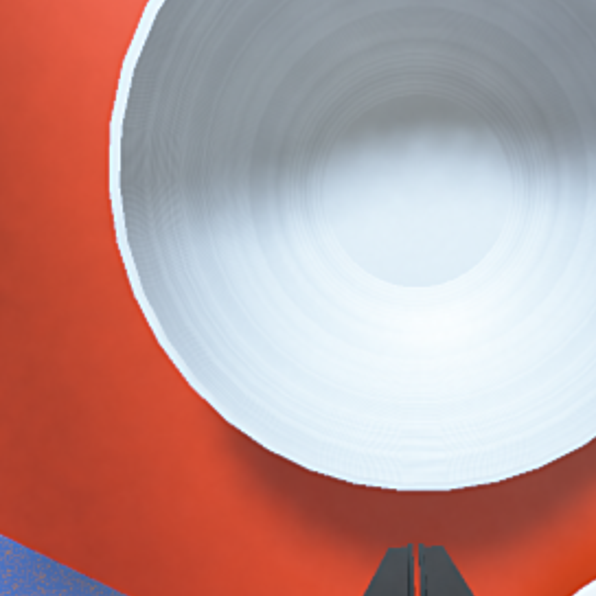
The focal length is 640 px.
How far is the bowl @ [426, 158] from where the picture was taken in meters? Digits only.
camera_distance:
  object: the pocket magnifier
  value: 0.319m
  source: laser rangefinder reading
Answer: 0.265
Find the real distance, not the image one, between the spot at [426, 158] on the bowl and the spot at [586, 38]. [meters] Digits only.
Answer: 0.073
